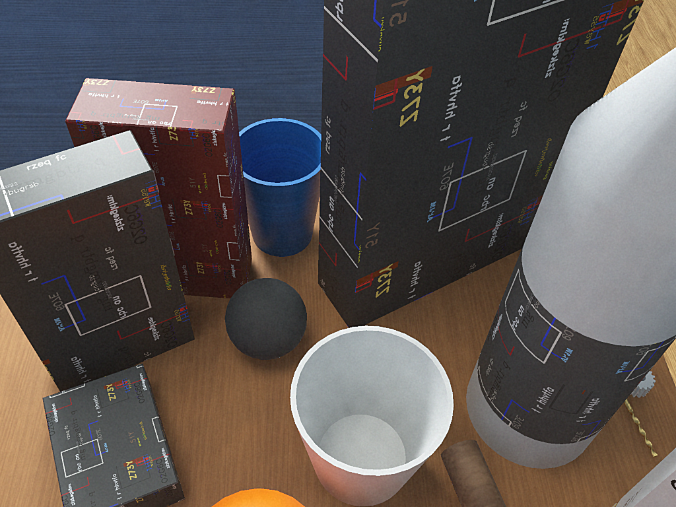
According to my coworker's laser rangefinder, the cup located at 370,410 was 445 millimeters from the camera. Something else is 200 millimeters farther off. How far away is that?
645 millimeters.
